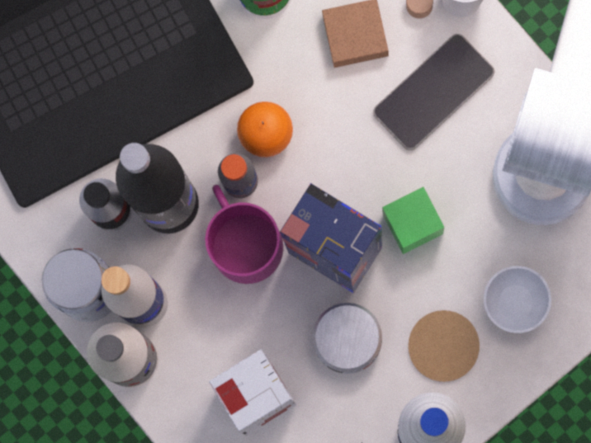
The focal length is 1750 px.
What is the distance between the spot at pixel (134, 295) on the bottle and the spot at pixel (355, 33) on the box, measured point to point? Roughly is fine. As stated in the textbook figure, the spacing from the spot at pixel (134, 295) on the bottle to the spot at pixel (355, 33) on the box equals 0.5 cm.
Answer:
It looks closer to 0.5 m, so I'd double-check that 0.5 cm.
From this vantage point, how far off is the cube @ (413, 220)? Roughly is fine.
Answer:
I'd say 2.1 m.
